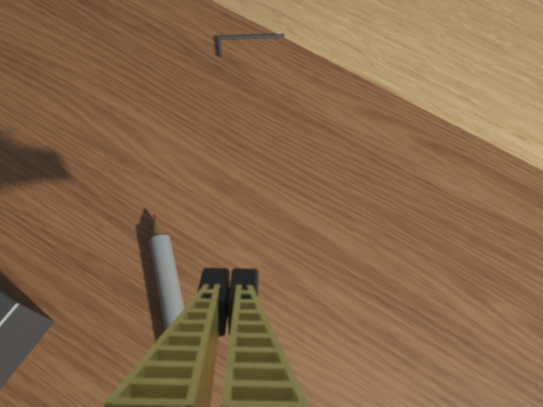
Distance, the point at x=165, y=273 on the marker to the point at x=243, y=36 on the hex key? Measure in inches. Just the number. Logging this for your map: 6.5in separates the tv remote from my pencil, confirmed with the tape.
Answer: 7.8
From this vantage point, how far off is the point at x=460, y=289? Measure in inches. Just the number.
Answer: 10.8
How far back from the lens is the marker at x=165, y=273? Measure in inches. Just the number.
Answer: 9.5
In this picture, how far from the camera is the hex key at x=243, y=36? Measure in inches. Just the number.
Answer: 13.3
